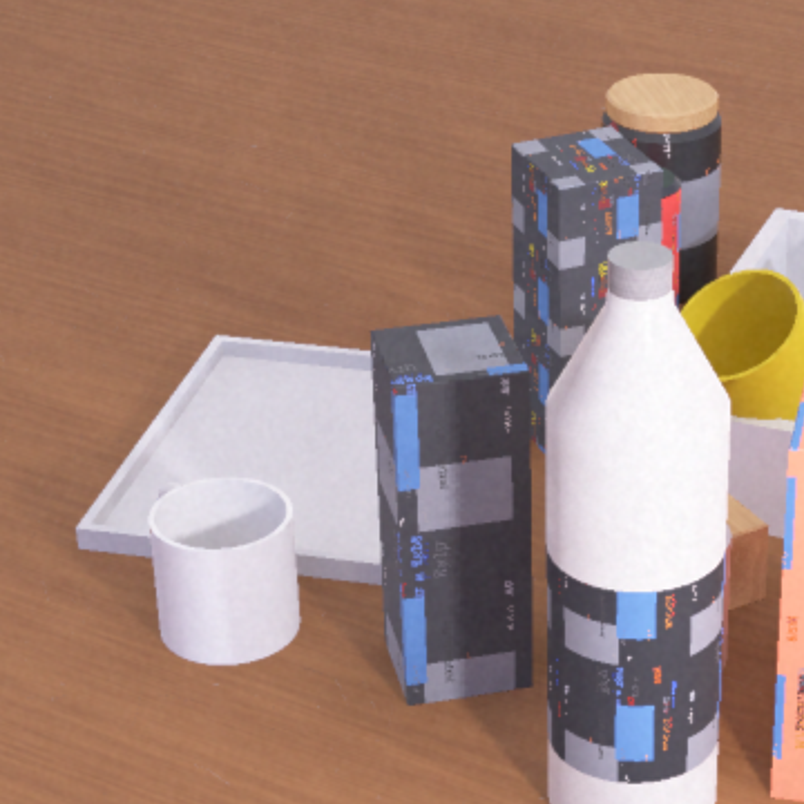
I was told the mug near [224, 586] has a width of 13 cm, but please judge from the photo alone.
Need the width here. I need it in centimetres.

7.8 cm

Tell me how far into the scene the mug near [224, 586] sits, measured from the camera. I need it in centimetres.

137.2 cm

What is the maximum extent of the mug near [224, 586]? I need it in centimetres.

11.1 cm

